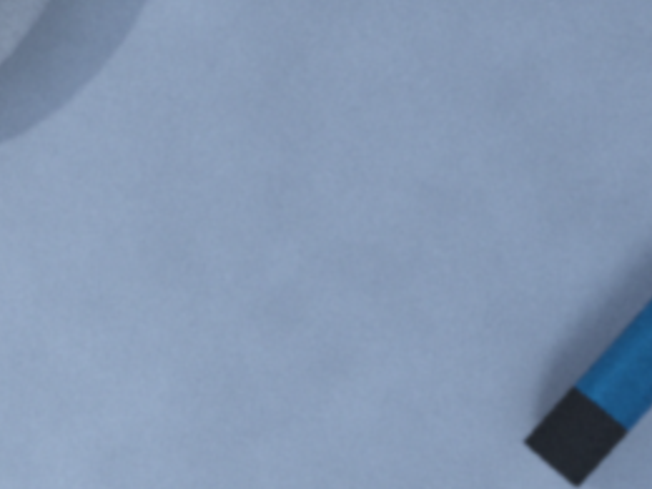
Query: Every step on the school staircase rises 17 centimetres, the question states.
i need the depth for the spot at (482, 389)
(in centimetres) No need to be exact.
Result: 29 centimetres
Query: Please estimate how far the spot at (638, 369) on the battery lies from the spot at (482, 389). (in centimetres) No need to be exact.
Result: 4 centimetres
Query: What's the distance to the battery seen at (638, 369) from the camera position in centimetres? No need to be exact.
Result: 27 centimetres
